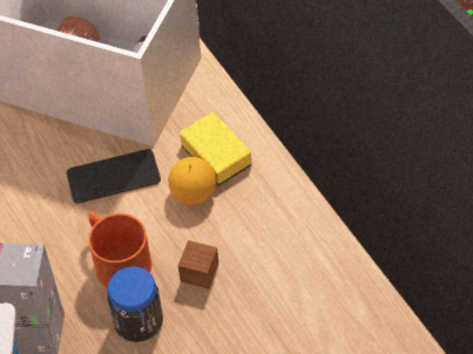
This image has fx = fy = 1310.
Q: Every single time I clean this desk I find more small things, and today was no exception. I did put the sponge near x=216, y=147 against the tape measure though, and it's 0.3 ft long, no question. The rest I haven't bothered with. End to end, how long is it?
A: 0.3 ft
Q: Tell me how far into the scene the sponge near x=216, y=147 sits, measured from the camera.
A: 5.7 ft
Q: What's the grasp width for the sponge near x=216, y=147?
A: 0.2 ft
